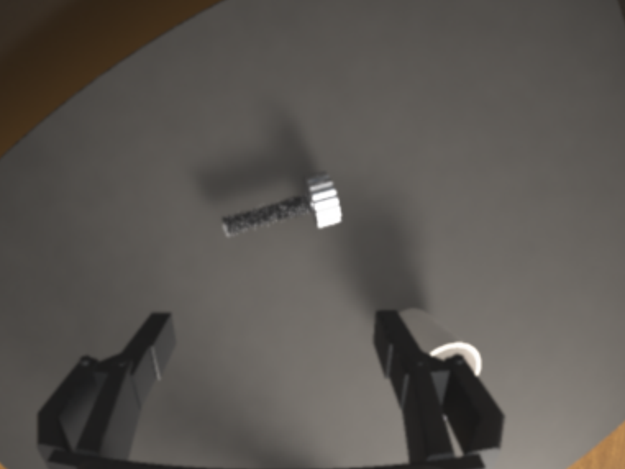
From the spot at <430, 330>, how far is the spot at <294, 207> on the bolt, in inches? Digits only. 7.2
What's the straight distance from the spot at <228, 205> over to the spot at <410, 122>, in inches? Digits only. 7.6
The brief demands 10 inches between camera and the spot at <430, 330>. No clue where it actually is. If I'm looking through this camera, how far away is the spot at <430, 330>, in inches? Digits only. 15.1
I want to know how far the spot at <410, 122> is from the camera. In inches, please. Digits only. 14.9
